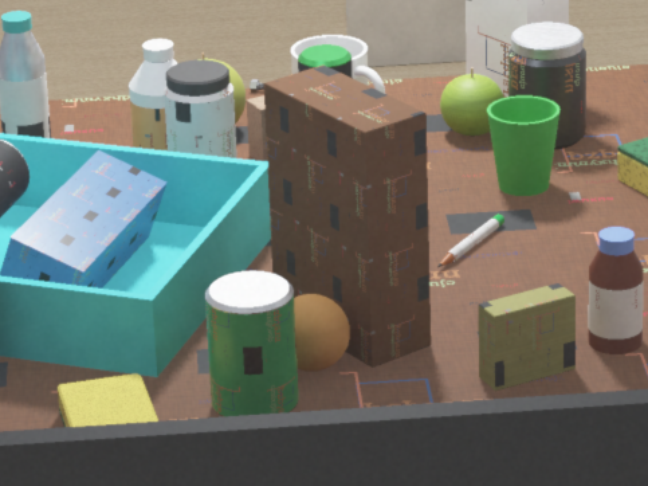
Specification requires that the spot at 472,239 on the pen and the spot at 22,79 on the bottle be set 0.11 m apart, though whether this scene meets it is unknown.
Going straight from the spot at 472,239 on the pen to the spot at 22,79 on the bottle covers 0.51 m.
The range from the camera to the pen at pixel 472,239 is 2.58 m.
